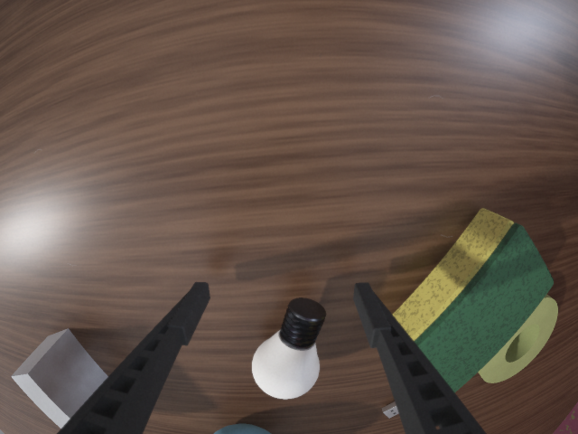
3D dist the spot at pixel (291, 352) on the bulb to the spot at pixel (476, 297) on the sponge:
8.2 cm
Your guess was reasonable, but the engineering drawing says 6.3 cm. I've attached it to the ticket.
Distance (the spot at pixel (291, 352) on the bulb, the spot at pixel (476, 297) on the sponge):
6.3 cm
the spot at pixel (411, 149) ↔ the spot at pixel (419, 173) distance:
0.9 cm
